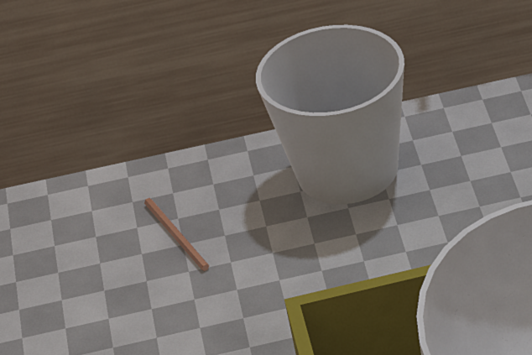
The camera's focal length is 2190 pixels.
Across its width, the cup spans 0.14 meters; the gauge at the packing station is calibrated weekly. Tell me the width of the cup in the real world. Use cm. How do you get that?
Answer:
True size ≈ 14.0 cm (as stated)
No estimate is needed, so the answer is 14.0 cm.
